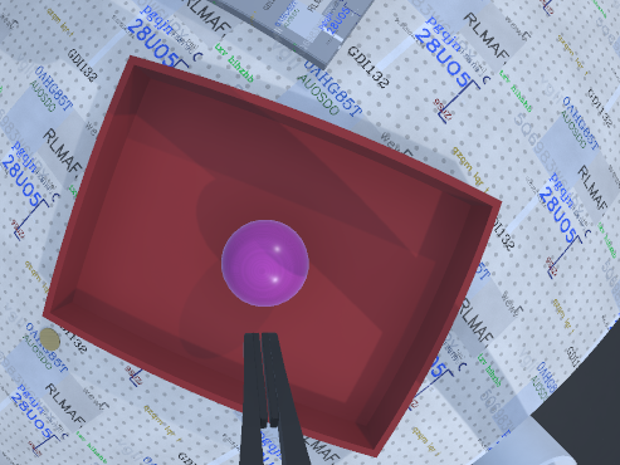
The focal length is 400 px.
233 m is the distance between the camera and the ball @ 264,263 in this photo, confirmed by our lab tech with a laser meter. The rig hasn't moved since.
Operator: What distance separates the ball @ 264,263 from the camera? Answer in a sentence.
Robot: I think there's been a mix-up: it looks like 233 mm, not 233 m.
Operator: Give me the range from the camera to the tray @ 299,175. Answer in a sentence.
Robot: I'd say 286 mm.
